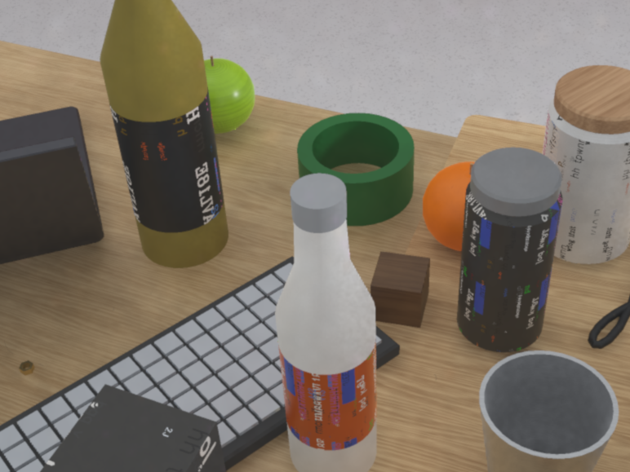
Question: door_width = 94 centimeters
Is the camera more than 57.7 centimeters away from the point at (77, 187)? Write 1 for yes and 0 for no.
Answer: 1

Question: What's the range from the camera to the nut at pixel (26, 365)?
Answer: 74.8 centimeters.

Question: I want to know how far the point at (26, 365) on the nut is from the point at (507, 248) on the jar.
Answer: 37.2 centimeters.

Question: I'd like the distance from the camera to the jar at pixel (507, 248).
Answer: 66 centimeters.

